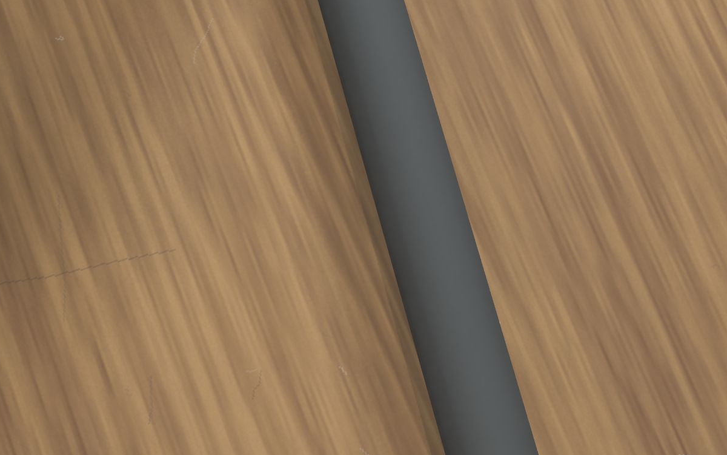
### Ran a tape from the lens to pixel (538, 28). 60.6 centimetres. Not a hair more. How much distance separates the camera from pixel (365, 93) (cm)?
~56.8 centimetres

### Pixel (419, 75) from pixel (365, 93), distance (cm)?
~2.1 centimetres

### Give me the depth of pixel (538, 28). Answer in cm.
60.6 centimetres

